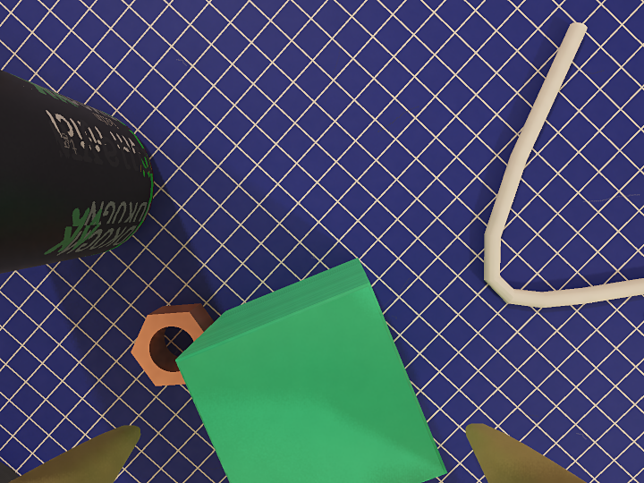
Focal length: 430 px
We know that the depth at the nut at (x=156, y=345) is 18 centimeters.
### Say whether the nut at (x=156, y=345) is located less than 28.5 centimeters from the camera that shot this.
yes

